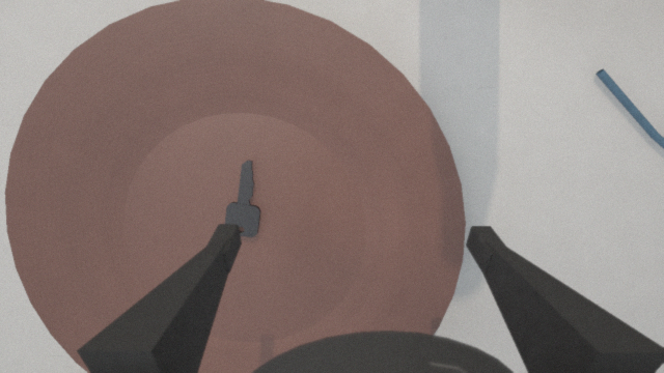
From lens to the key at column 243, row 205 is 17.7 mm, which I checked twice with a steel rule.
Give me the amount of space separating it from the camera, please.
About 17.7 cm, going by the photo. Is 17.7 mm a typo?

